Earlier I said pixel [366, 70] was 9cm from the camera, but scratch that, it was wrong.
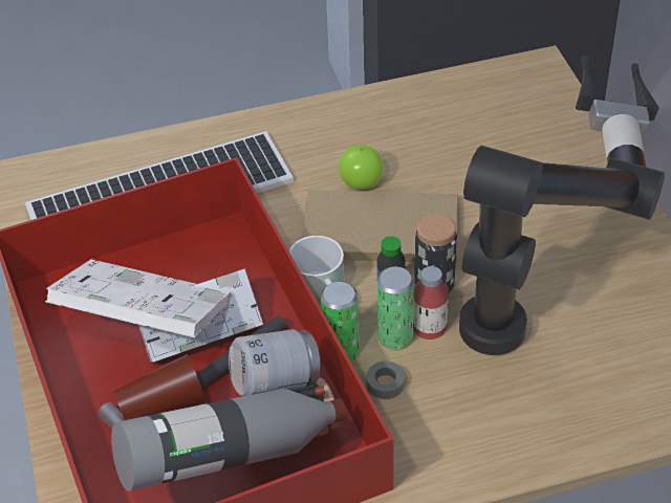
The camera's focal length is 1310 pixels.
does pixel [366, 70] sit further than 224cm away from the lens yes
